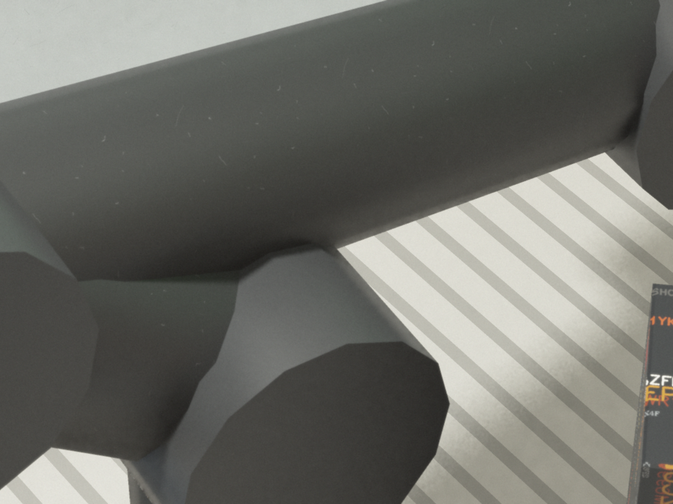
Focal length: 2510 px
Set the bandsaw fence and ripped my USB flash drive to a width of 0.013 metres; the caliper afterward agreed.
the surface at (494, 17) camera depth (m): 0.677
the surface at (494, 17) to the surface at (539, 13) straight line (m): 0.017
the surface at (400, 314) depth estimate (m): 0.922
